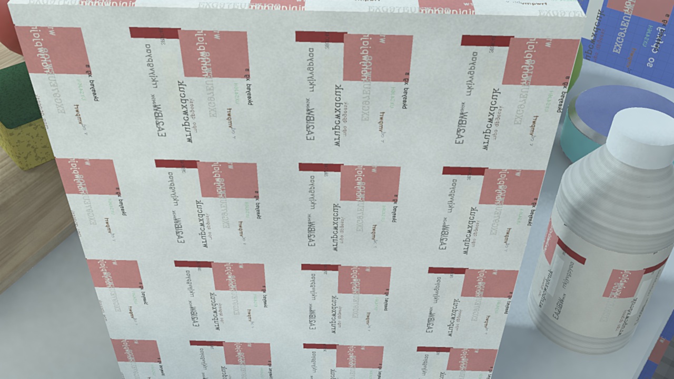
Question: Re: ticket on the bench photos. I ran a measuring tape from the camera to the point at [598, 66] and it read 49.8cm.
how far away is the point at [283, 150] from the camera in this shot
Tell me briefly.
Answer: 19.7cm.

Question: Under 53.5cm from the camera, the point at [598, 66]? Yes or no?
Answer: yes

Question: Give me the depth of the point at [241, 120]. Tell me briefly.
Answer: It's 19cm away.

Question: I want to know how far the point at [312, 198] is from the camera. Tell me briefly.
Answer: The depth is 20.8cm.

